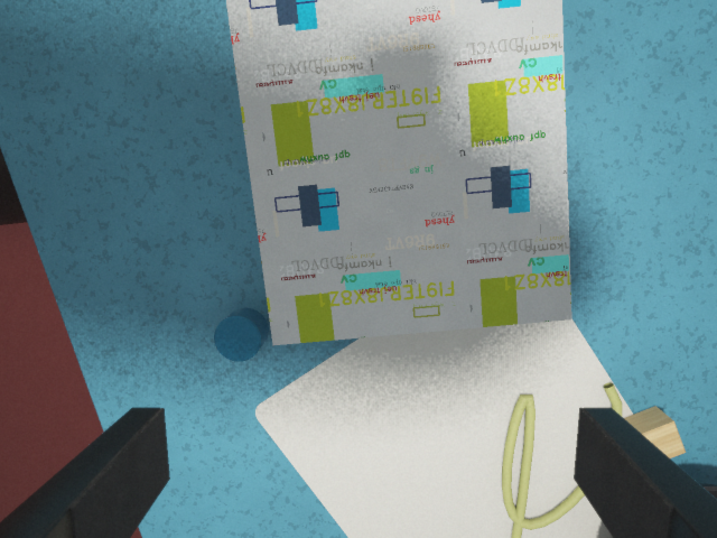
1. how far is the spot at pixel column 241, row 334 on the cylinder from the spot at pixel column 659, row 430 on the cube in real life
259 mm
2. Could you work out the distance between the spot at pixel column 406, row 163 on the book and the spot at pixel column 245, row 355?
148 mm
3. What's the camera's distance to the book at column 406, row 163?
264 mm
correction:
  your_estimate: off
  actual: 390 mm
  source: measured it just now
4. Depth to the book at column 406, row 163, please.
390 mm
